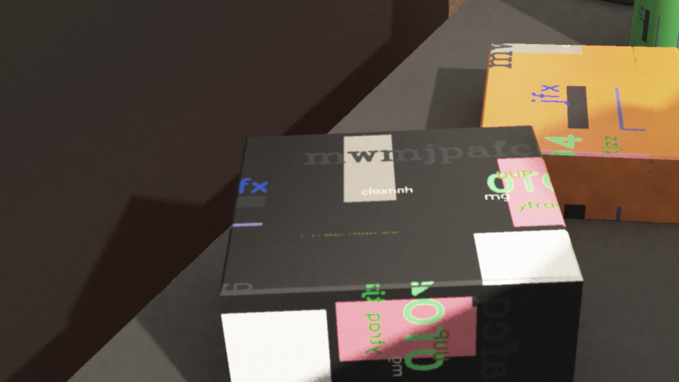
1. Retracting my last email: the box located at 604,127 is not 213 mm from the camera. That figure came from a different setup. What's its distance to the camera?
337 mm, roughly.
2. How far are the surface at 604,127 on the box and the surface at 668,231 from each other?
About 41 mm, straight-line.
